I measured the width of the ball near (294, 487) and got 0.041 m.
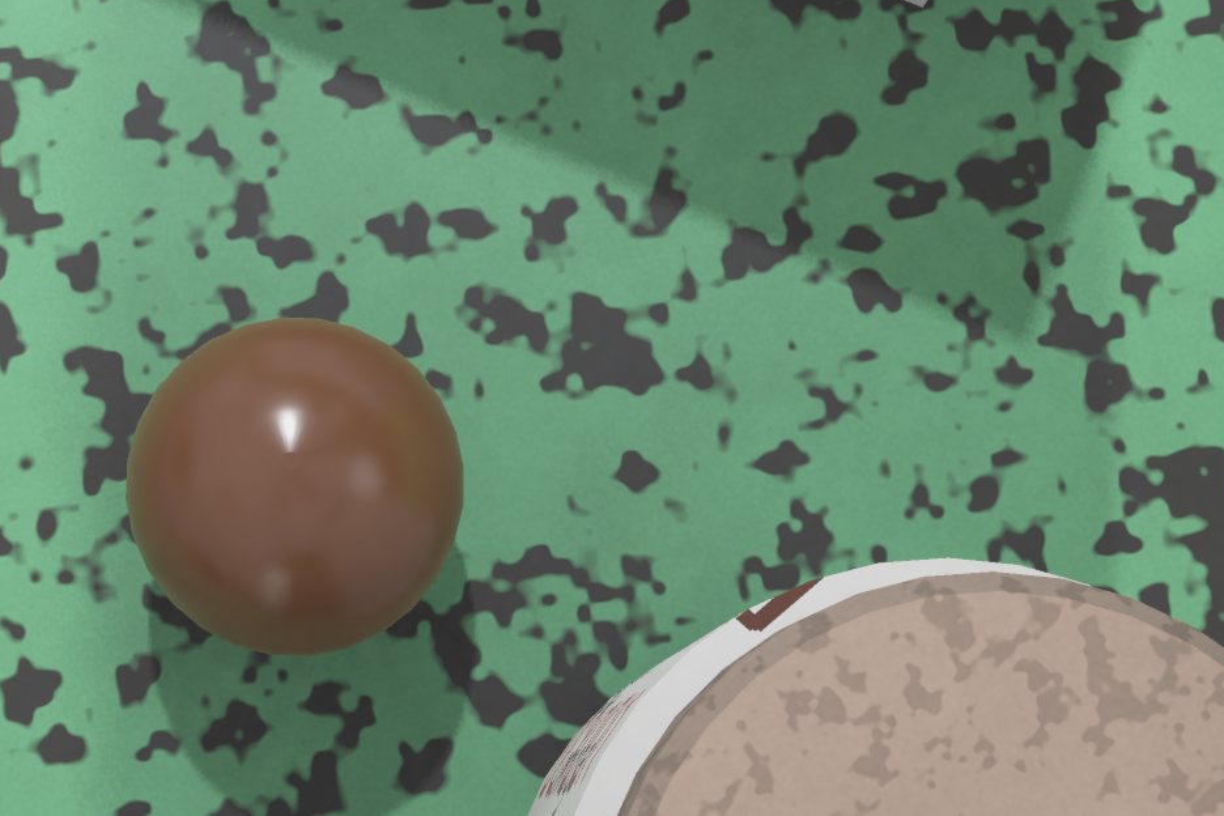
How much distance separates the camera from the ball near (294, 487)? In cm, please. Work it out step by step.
True span = 4.1 cm (as stated)
Opposite edges: (132, 446), (457, 527)
Span in pixels = √((457 - 132)² + (527 - 446)²) = 335 px
Focal length ≈ 2510 px
Distance = focal length · true span / span in pixels = 2510 · 4.1 / 335 = 30.7 cm
